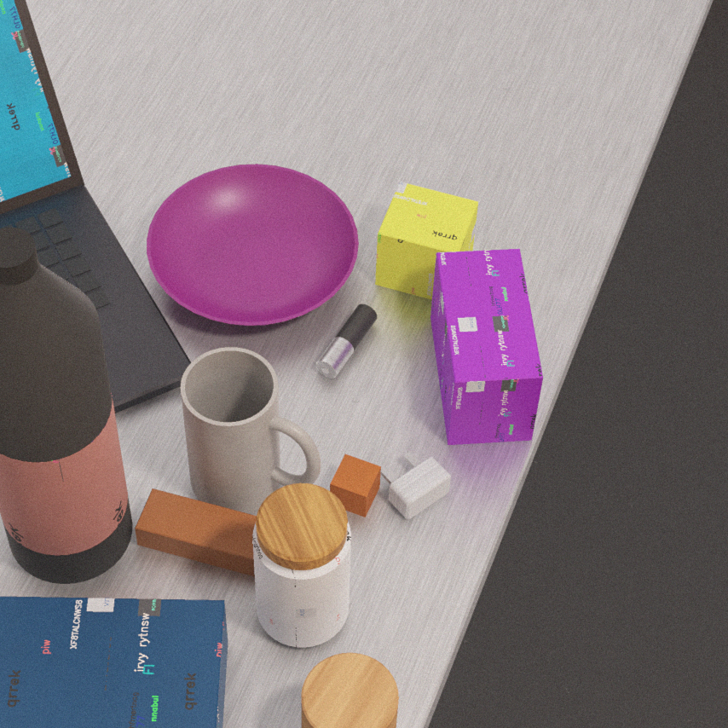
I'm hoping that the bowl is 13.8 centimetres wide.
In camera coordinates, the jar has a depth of 108 centimetres.
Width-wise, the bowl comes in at 16.7 centimetres.
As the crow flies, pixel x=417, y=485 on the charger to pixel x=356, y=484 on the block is 4.4 centimetres.
